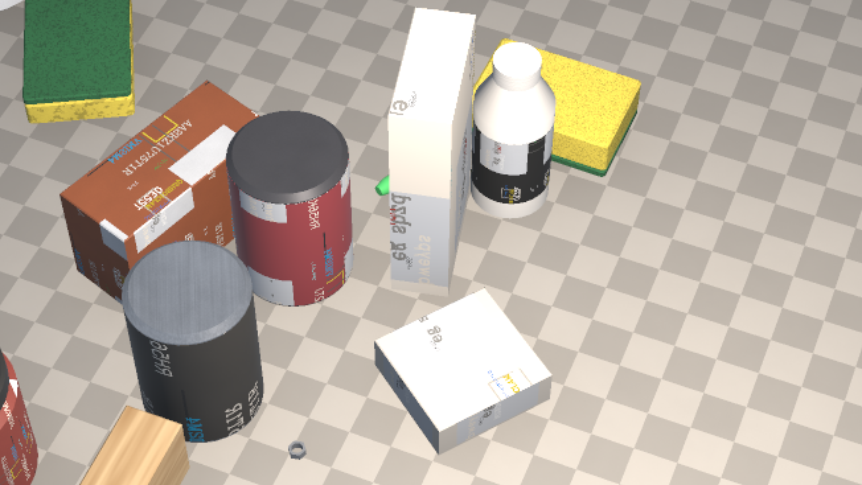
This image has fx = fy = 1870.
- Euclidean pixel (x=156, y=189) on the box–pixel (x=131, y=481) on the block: 19.2 cm
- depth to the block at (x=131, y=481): 104.9 cm
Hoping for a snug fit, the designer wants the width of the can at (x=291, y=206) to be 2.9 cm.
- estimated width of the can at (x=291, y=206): 7.2 cm
